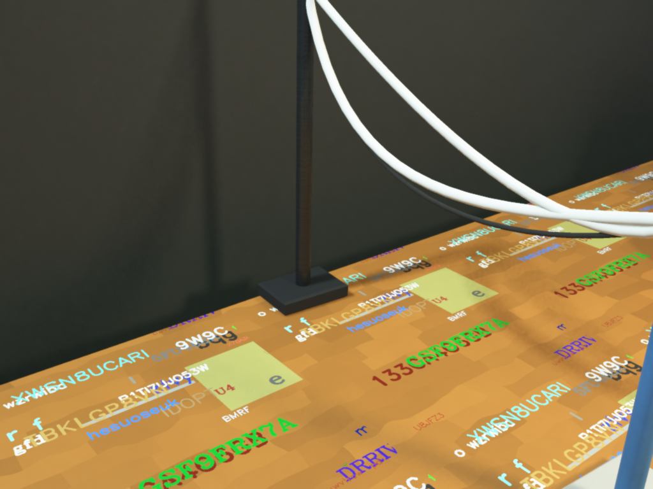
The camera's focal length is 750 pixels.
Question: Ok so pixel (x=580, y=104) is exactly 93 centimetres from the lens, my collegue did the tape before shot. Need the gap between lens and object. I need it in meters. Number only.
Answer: 0.93

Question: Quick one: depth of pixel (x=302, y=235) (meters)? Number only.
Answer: 0.553

